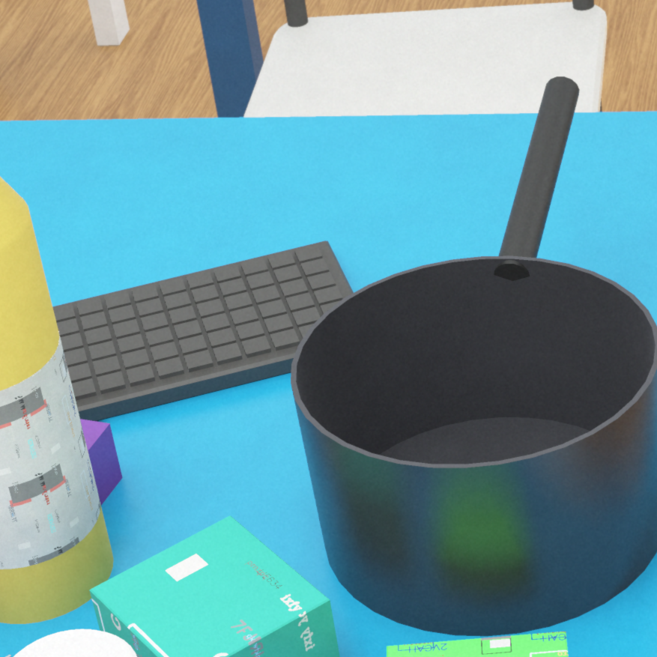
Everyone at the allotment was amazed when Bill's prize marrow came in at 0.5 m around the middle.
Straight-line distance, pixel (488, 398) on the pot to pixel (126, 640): 0.291 m.
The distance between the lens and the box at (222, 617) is 1.105 m.
